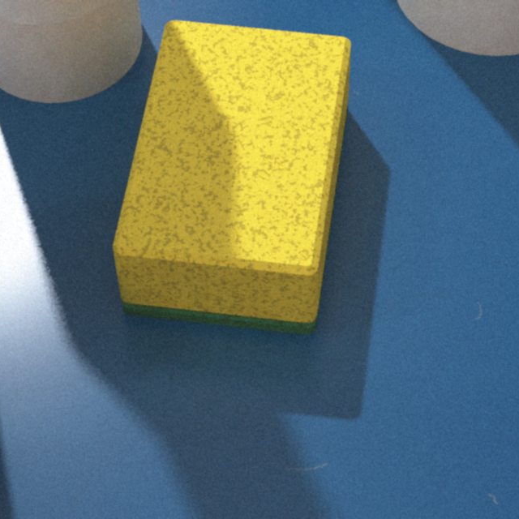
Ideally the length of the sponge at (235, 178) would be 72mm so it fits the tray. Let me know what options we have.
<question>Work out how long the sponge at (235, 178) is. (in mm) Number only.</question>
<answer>101</answer>
